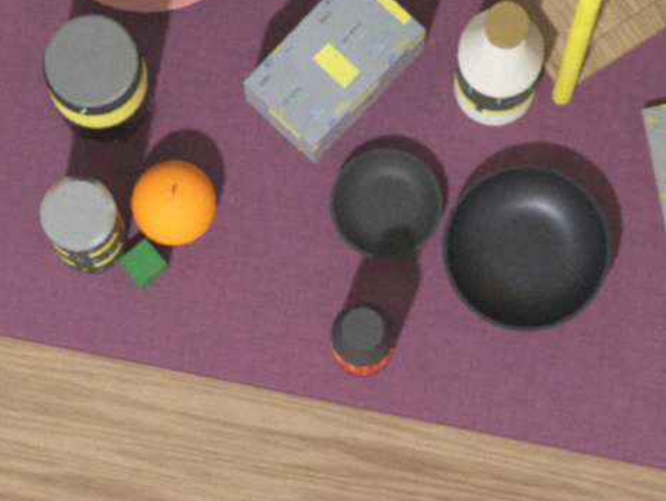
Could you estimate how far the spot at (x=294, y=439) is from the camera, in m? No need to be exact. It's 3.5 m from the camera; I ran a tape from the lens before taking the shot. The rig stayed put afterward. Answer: Depth: 3.5 m.
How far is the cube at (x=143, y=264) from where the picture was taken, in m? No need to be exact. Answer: 2.7 m from the camera.
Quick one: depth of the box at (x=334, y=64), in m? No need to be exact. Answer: 2.6 m from the camera.
